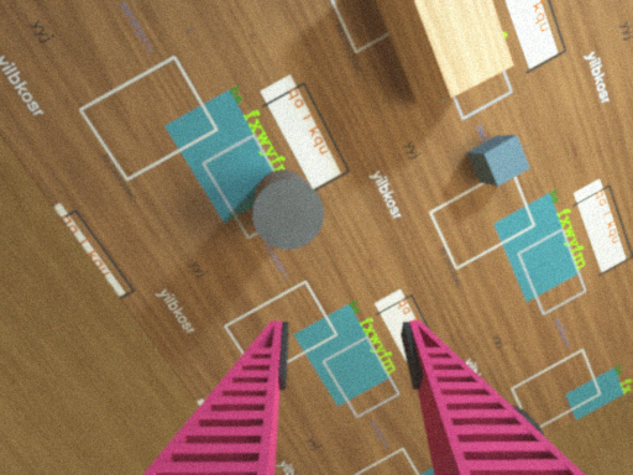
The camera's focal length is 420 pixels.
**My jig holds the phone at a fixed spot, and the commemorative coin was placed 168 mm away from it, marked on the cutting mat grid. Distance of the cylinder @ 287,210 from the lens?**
The depth is 282 mm.

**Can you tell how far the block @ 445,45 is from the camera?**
Estimated at 290 mm.

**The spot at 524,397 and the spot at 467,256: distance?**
Straight line: 179 mm.

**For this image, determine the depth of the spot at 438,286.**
It's roughly 406 mm from the lens.

